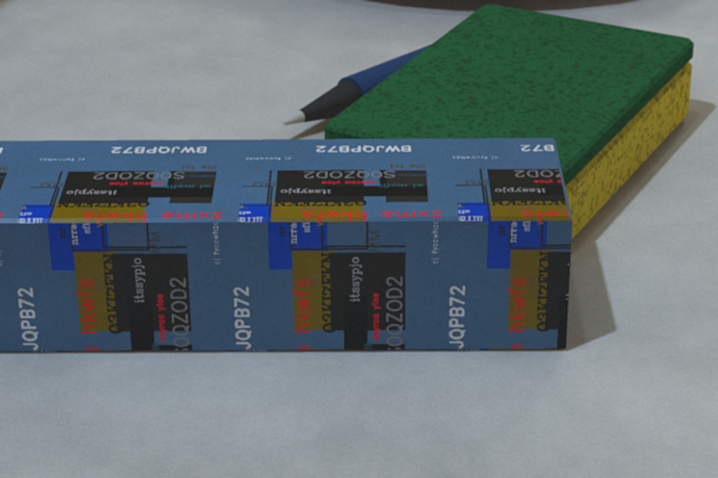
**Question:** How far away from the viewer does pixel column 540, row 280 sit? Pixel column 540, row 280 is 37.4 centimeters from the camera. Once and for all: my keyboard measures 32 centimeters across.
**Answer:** 37.4 centimeters.

